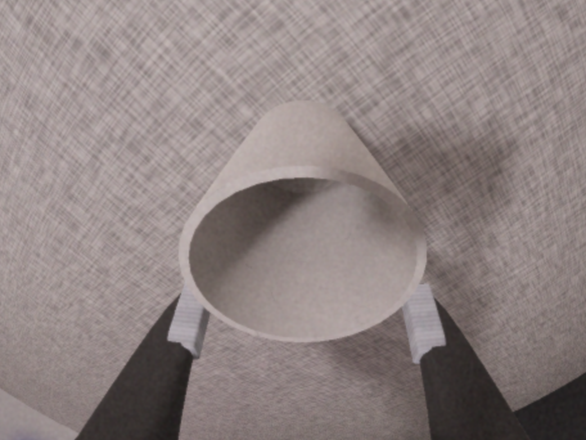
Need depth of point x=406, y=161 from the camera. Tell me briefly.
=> Seen from the camera, point x=406, y=161 lies at a depth of 16.1 centimetres.
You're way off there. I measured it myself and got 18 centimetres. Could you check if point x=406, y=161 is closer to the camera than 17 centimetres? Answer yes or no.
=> no
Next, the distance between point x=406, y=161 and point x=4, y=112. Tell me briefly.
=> Measured in 3D, the distance from point x=406, y=161 to point x=4, y=112 is 26.2 centimetres.
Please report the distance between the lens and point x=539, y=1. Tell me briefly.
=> Point x=539, y=1 sits 11.6 centimetres from the camera.
